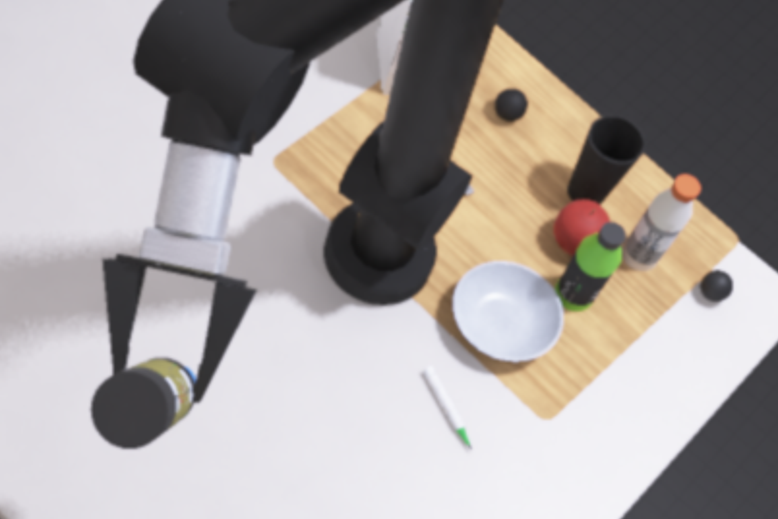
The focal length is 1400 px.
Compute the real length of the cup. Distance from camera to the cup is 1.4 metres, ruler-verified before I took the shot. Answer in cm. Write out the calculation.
Depth ≈ 140.0 cm (given)
Opposite edges: (593, 200), (624, 118)
Size in the image = √((624 - 593)² + (200 - 118)²) = 88 px
True size = depth · size in the image / focal length = 140.0 · 88 / 1400 = 8.8 cm
